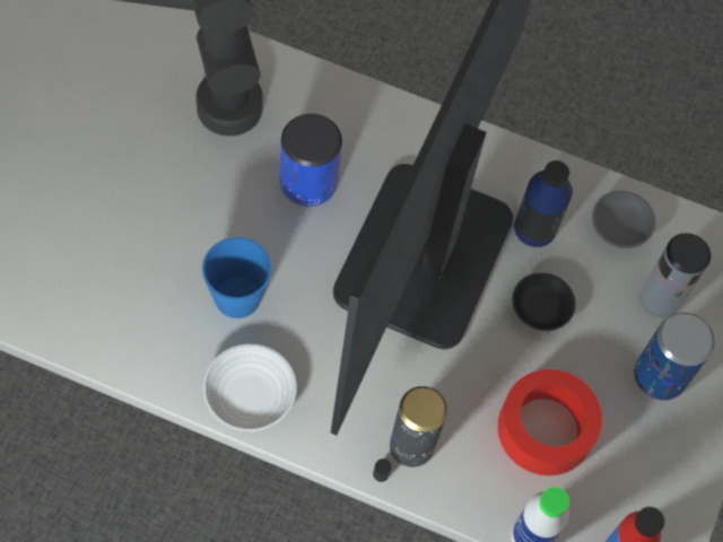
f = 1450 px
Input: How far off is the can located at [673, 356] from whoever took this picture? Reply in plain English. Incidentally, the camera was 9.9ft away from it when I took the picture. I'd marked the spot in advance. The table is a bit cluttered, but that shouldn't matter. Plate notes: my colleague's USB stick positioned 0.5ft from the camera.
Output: You said it's 9.9ft.
